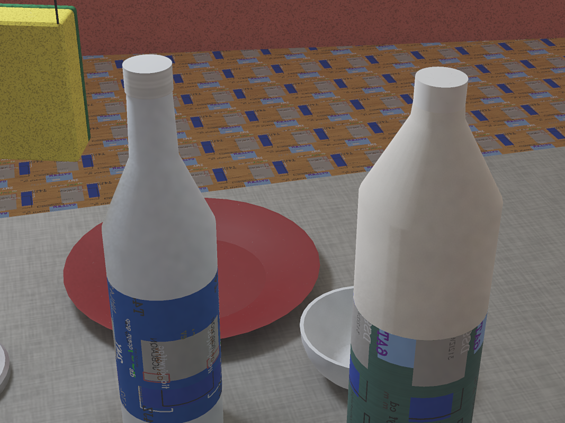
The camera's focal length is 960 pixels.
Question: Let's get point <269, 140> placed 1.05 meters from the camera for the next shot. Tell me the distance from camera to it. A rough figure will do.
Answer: About 3 meters from the camera.

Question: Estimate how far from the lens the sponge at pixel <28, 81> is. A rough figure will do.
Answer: Approximately 0.64 meters.

